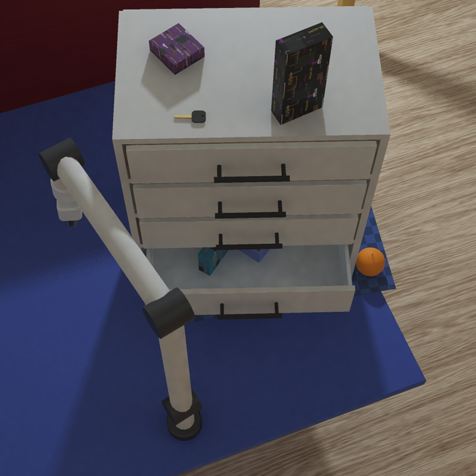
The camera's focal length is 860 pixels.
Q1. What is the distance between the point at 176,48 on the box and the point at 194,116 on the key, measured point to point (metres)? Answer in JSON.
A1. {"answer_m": 0.14}

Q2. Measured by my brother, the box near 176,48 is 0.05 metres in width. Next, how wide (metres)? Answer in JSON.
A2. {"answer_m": 0.05}

